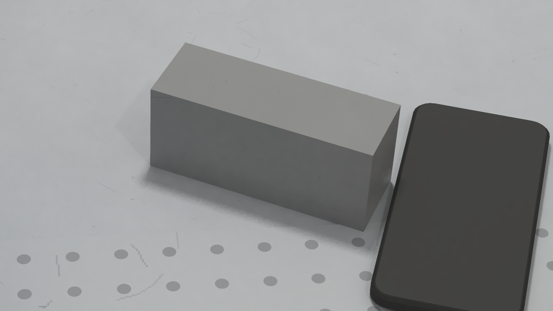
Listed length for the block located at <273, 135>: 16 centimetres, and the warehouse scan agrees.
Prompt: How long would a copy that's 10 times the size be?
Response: 160 centimetres

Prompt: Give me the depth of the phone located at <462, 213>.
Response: 105.9 centimetres

